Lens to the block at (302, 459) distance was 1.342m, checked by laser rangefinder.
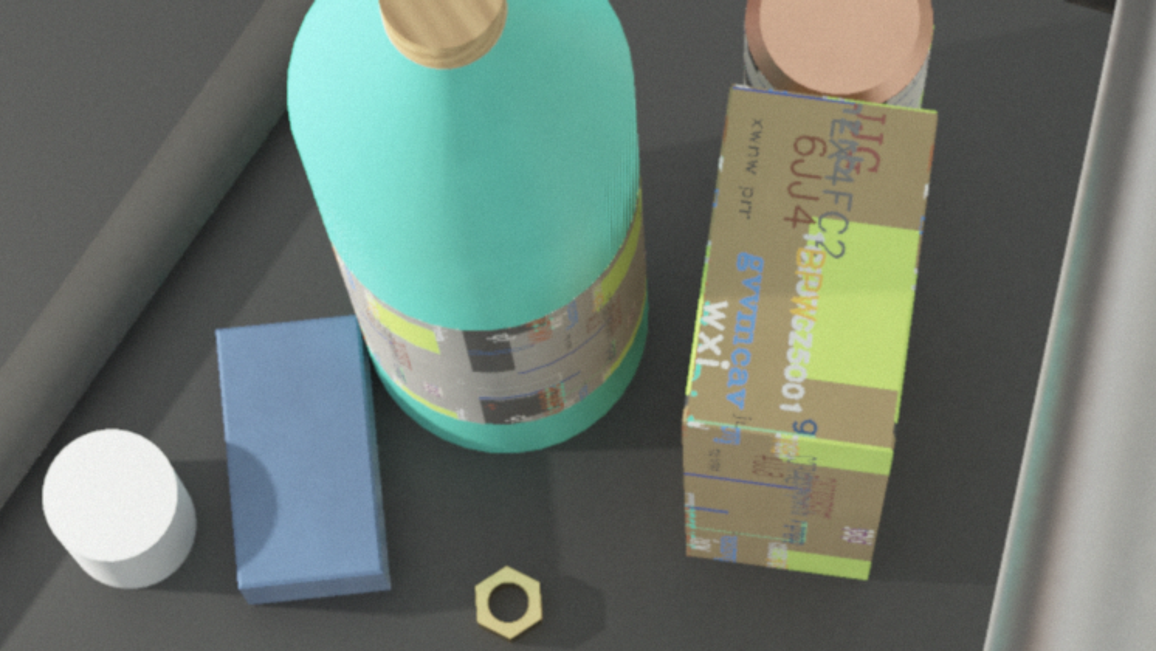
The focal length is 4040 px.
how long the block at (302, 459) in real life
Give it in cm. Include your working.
Depth = 134.2 cm (your figure)
Opposite edges: (289, 323), (315, 597)
Apparent size = √((315 - 289)² + (597 - 323)²) = 275 px
Physical size = depth × apparent size / focal length = 134.2 × 275 / 4040 = 9.1 cm
